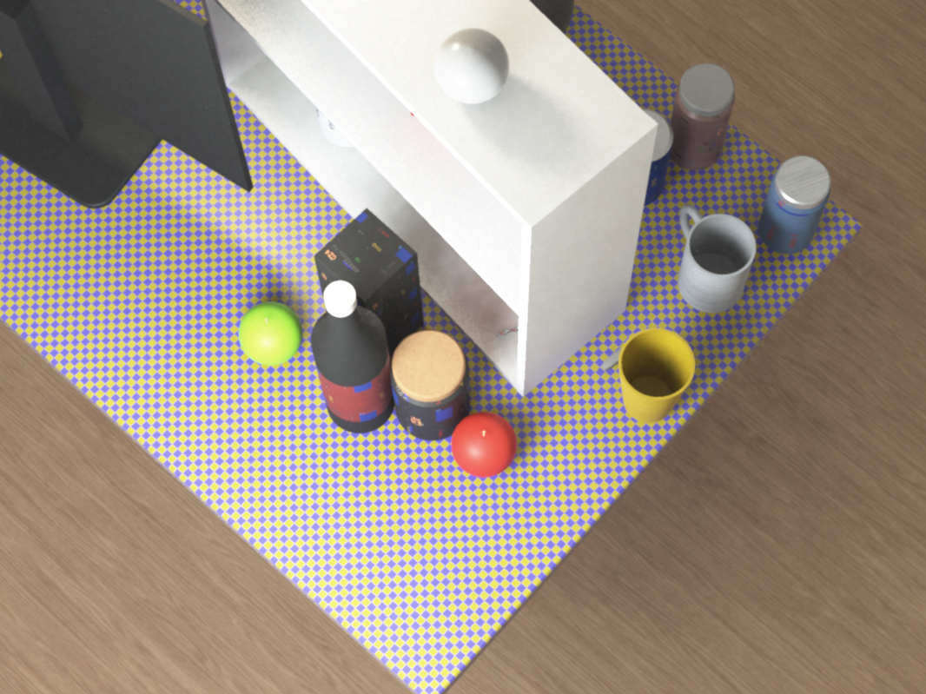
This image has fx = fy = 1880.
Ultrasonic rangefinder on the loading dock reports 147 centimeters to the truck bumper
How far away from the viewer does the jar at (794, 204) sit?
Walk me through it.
Real size ~ 6.2 cm
Edges: (767, 195), (822, 213)
Apparent size = sqrt((822 - 767)**2 + (213 - 195)**2) = 58 px
Distance from the camera = focal length * real size / apparent size = 1880 * 6.2 / 58 = 201.0 cm
